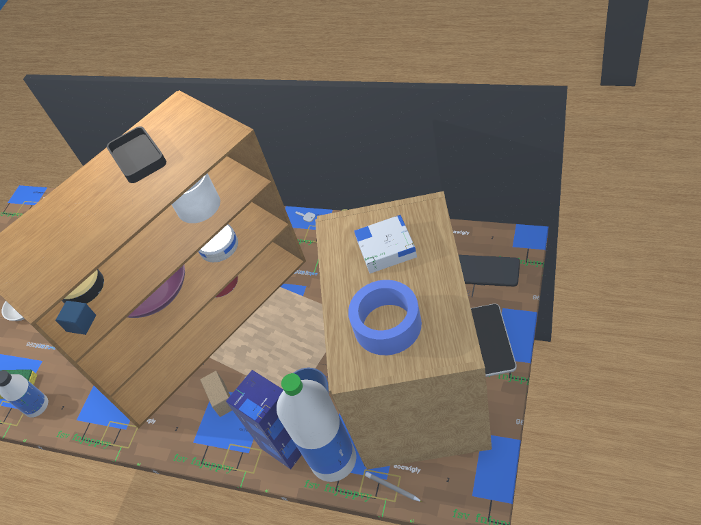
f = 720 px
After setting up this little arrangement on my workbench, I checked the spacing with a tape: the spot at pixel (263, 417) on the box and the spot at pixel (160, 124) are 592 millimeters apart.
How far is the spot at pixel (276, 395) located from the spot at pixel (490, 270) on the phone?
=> 559 millimeters
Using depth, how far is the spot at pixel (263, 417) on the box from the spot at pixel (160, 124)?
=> 592 millimeters
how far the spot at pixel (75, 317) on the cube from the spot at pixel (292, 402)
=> 428 millimeters
